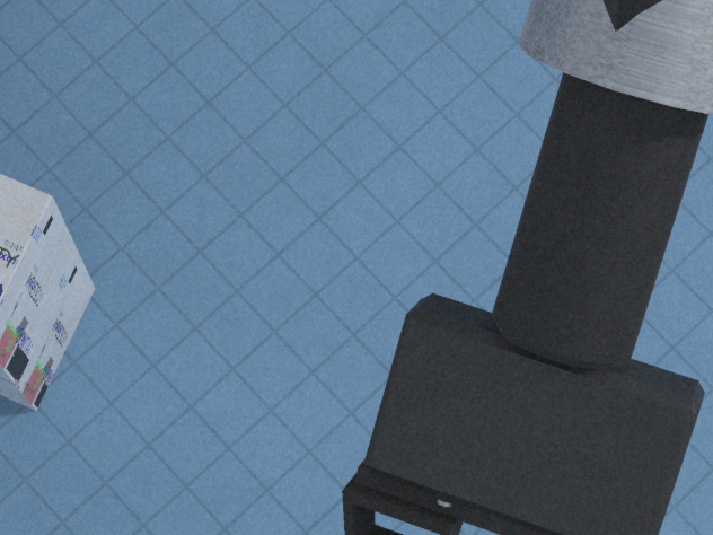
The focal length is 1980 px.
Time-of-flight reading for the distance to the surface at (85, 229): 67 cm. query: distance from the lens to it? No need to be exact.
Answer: It's 67 cm, as stated.
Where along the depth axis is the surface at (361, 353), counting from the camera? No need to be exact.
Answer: The depth is 66 cm.
